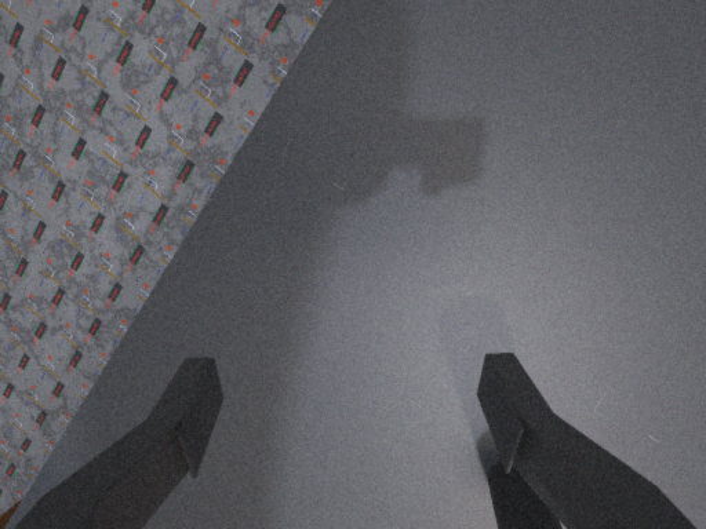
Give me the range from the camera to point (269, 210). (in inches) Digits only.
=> 10.1
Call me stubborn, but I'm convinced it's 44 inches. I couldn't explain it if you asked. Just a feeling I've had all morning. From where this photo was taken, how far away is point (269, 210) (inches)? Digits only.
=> 10.1
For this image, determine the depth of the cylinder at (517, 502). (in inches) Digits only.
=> 9
